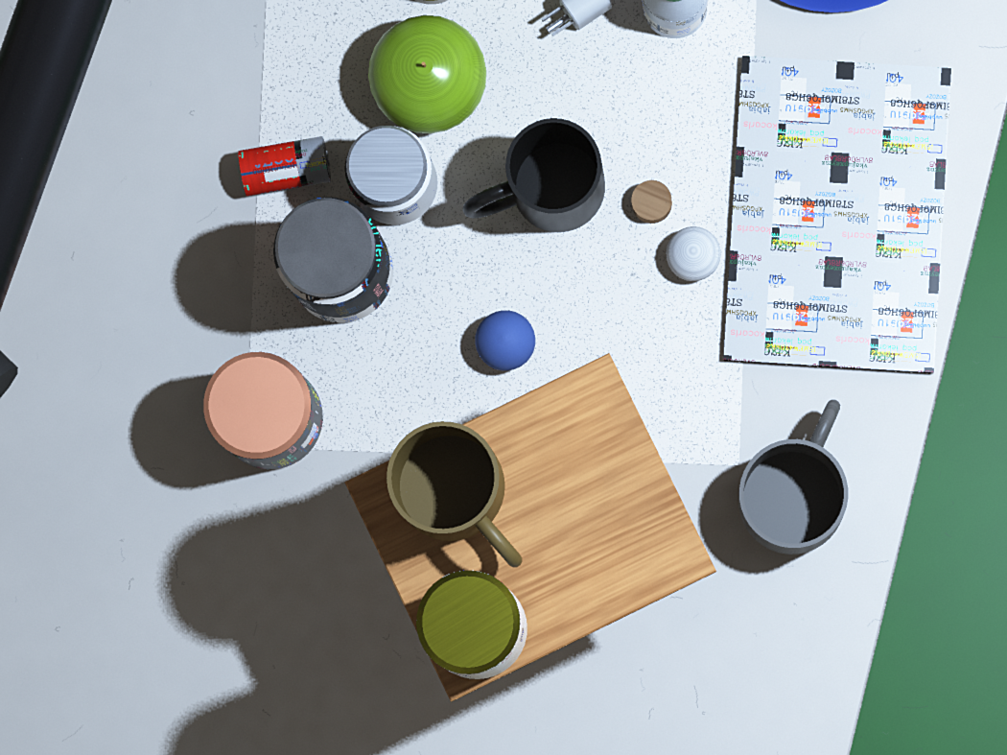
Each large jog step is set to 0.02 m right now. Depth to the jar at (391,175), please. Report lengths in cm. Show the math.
Real span ≈ 5.9 cm
Opposite edges: (352, 194), (429, 156)
Apparent span = √((429 - 352)² + (194 - 156)²) = 86 px
Focal length ≈ 4740 px
Depth = focal length · real span / apparent span = 4740 · 5.9 / 86 = 325.2 cm
